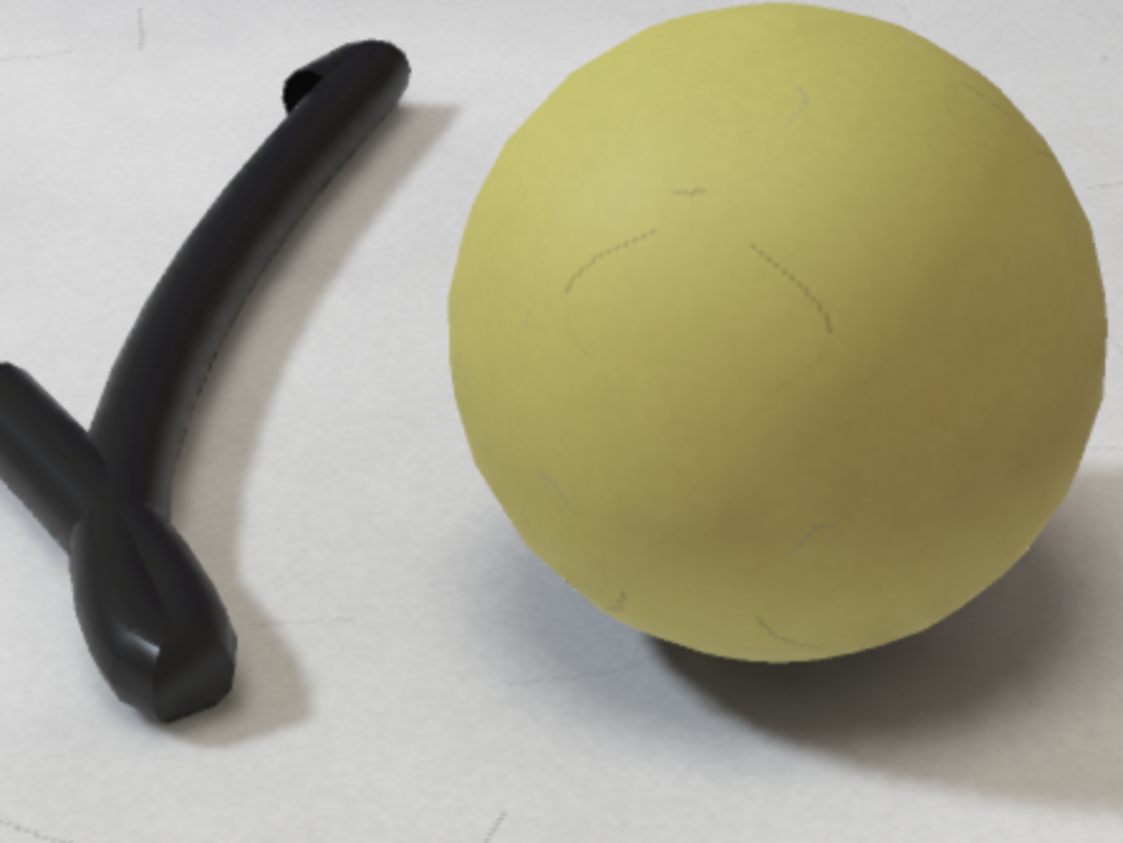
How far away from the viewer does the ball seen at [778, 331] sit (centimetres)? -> 18.9
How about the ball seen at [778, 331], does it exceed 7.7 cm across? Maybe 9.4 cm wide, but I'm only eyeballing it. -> No.
